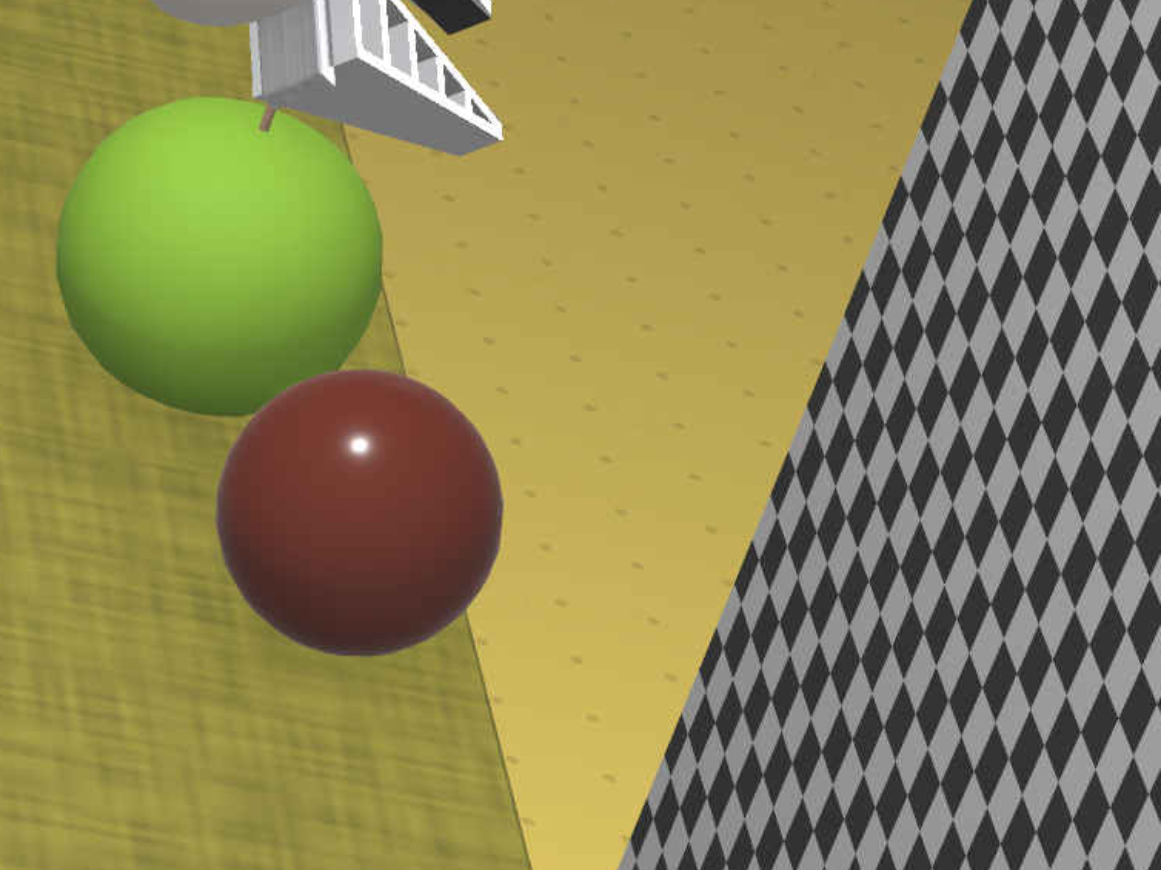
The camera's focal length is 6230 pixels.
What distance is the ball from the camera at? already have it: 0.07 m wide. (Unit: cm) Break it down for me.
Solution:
Physical size ≈ 7.0 cm (given)
Opposite edges: (216, 512), (502, 512)
Apparent size = 502 - 216 = 286 px
Depth = focal length × physical size / apparent size = 6230 × 7.0 / 286 = 152.5 cm
